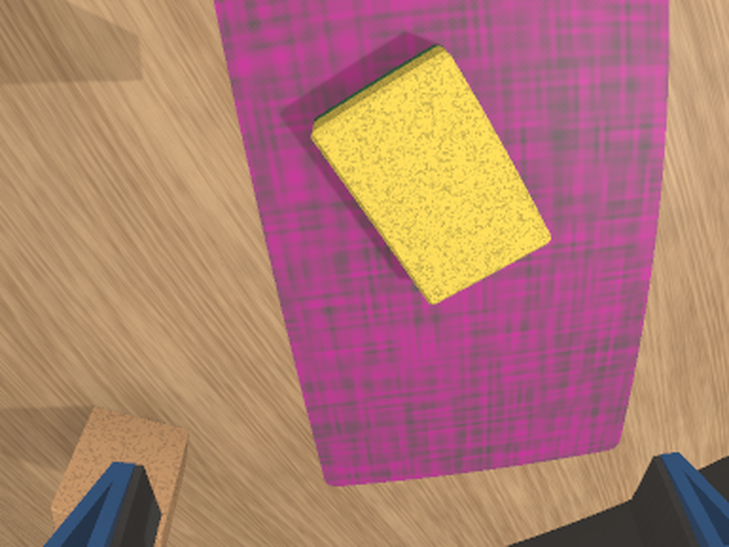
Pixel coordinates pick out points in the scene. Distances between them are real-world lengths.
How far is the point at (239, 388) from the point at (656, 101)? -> 28.5 centimetres
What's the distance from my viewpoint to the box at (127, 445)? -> 34.5 centimetres
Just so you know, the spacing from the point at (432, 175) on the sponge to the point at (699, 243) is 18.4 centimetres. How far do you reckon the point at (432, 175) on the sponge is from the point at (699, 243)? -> 18.4 centimetres
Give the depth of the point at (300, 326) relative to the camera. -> 35.4 centimetres
